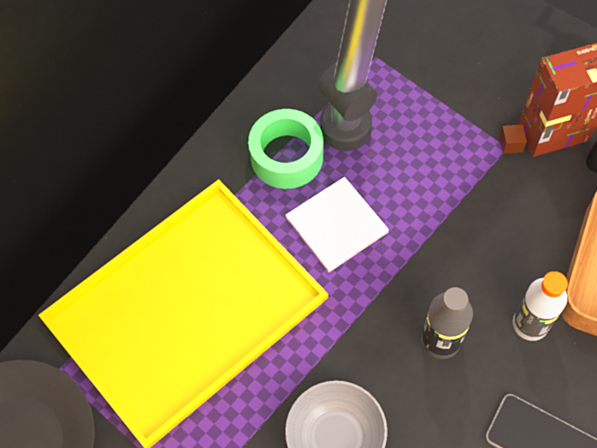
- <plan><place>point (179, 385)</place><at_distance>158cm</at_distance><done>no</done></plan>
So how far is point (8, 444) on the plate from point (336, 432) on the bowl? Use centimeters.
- around 43cm
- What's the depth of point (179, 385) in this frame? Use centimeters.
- around 124cm
